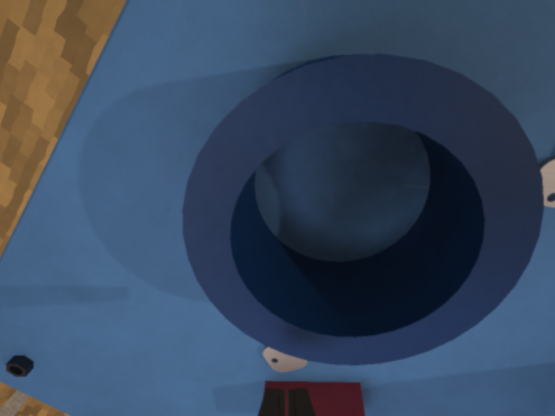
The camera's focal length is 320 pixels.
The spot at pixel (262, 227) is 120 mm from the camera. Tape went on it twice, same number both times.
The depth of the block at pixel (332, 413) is 145 mm.
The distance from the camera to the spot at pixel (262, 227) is 120 mm.
